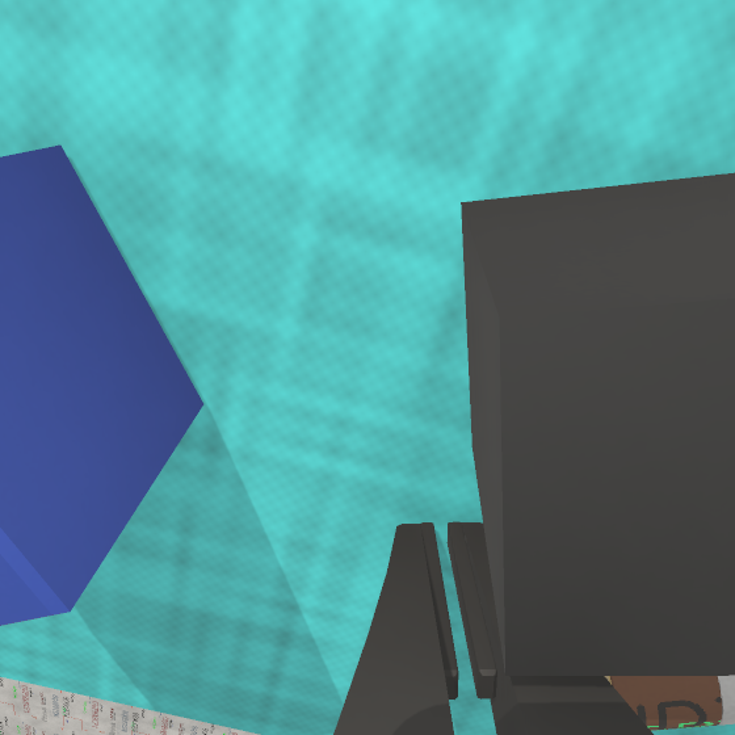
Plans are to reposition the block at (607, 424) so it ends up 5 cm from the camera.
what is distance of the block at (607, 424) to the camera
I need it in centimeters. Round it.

4 cm.

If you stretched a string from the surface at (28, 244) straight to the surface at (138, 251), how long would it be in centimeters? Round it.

2 cm.

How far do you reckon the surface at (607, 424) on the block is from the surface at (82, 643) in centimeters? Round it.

13 cm.

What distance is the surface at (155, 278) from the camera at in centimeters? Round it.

8 cm.

